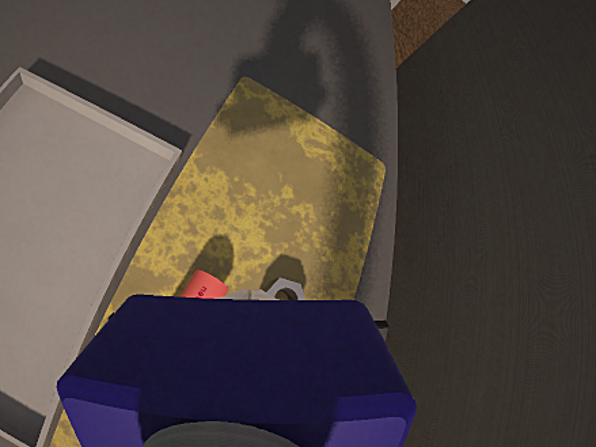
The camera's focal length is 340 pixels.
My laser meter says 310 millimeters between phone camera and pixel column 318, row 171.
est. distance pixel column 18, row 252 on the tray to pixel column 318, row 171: 260 millimeters
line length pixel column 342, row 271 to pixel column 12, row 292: 262 millimeters
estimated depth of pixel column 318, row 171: 310 millimeters
